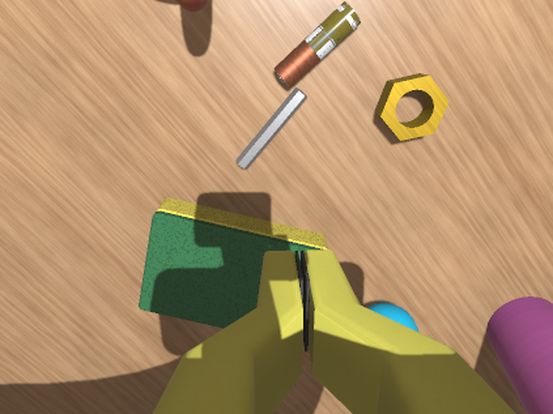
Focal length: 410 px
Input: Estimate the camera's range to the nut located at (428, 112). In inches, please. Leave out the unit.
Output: 9.3
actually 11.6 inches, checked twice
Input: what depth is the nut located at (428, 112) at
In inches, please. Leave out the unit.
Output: 11.6
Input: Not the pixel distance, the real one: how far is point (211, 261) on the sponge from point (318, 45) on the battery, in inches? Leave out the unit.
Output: 6.8
